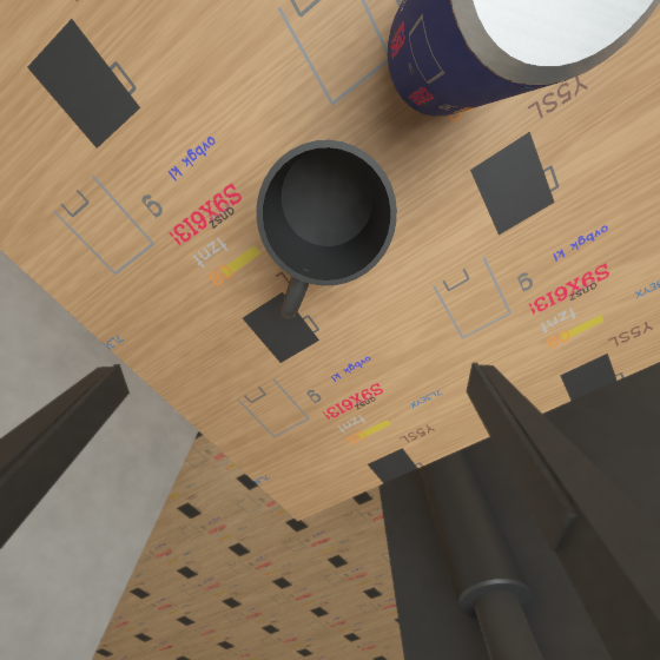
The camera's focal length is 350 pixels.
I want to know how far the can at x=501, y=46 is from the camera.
About 103 mm.
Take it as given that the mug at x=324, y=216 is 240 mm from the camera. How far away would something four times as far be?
960 mm.
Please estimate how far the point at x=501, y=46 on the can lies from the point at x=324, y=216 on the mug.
About 147 mm.
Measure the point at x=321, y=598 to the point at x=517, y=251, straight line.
About 2082 mm.
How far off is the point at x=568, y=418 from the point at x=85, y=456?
About 774 mm.
